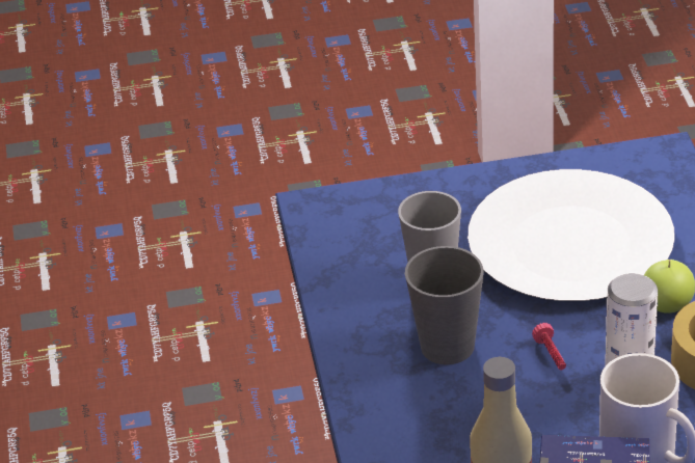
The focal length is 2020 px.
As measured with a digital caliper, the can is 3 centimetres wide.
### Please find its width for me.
I'll go with the given 3 centimetres.

